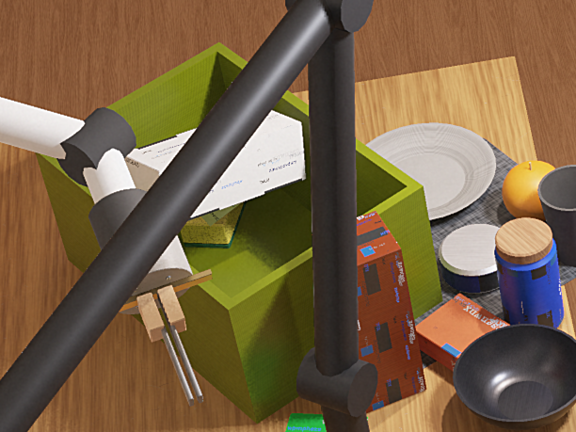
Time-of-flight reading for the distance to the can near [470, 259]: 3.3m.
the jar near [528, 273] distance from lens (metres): 3.14
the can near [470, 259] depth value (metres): 3.3
